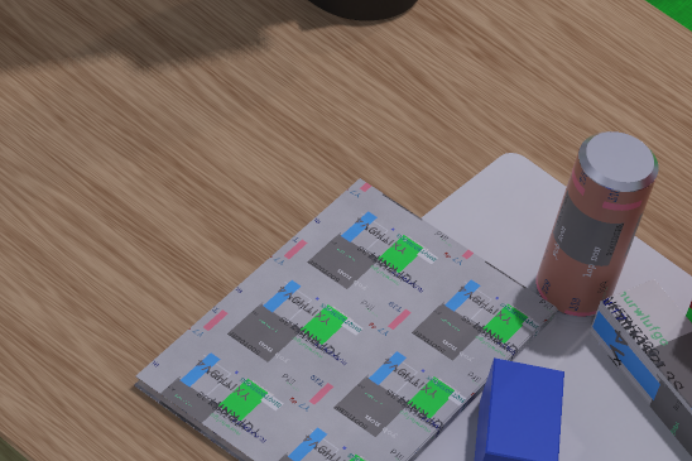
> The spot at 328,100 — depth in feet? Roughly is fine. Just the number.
6
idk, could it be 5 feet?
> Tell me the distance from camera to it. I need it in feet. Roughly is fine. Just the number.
6
